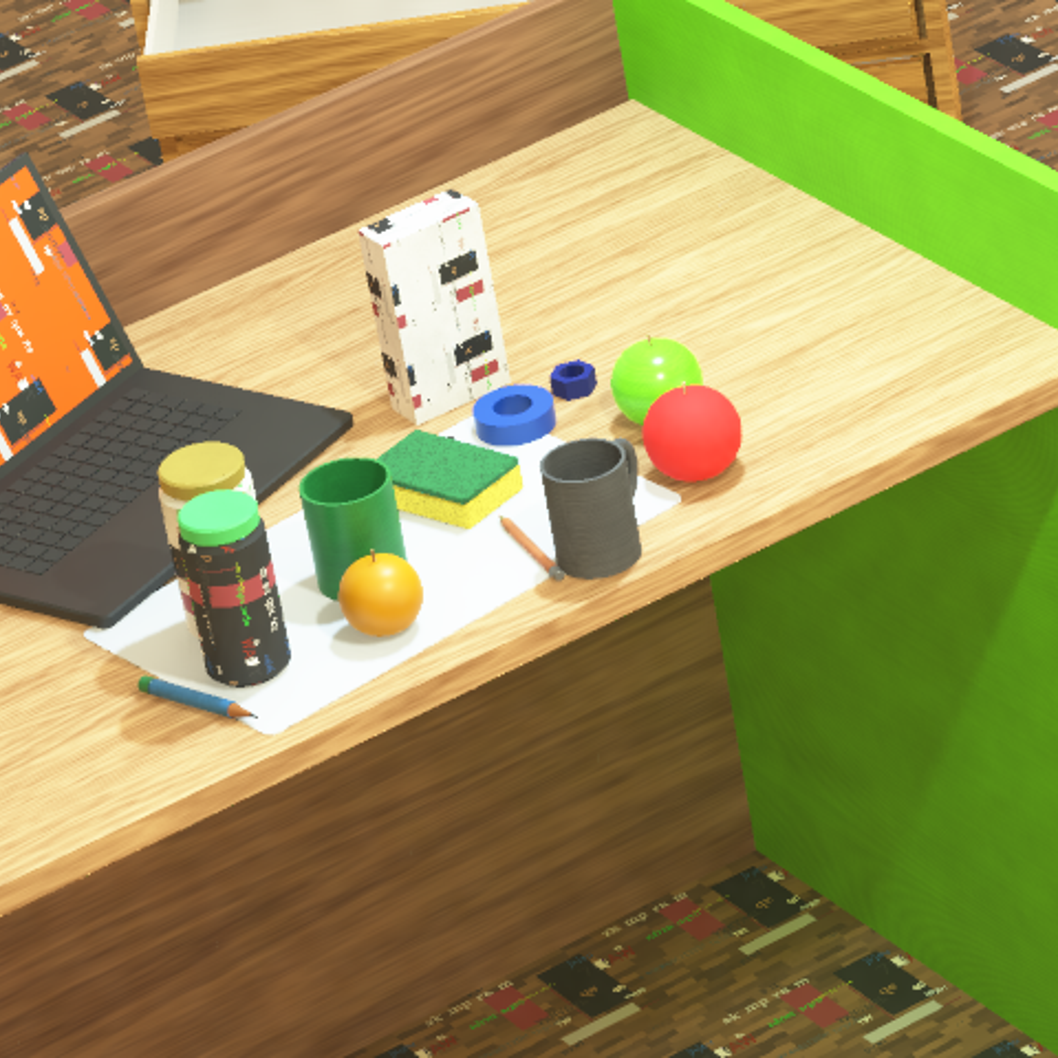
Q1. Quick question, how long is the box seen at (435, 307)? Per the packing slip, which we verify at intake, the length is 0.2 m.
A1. 0.2 m

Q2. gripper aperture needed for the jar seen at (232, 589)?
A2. 0.07 m

